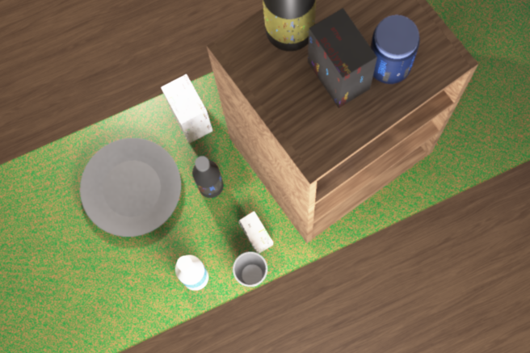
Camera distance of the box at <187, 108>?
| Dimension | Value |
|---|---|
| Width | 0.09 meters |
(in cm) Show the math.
Real size = 9.0 cm (as stated)
Endpoints: (174, 116), (200, 102)
Apparent size = sqrt((200 - 174)^2 + (116 - 102)^2) = 30 px
Focal length ≈ 1010 px
Distance = focal length * real size / apparent size = 1010 * 9.0 / 30 = 303.0 cm
